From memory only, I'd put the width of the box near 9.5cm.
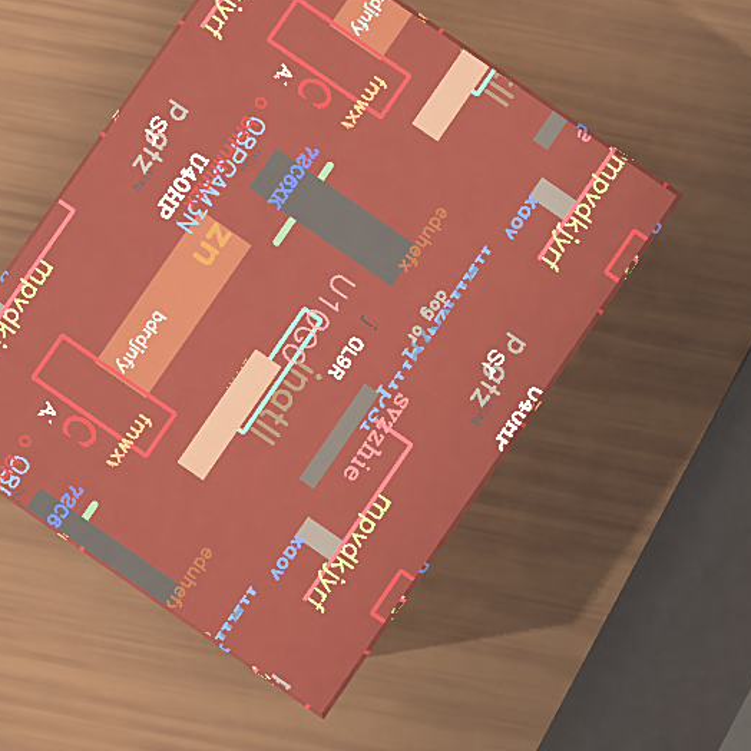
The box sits 18.8cm from the camera.
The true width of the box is 7.3cm.
